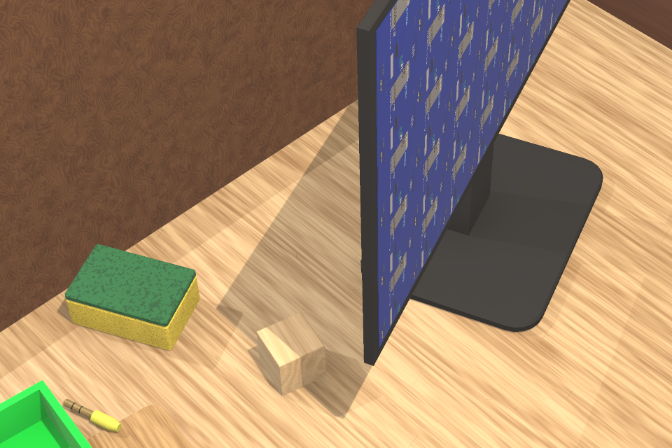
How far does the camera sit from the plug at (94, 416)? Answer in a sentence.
The camera is separated from the plug at (94, 416) by 1127 millimeters.
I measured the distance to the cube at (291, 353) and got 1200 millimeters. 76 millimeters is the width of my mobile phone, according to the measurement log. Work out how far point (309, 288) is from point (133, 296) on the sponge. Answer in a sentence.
The direct distance between point (133, 296) on the sponge and point (309, 288) works out to 168 millimeters.
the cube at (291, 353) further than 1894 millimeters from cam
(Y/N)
N
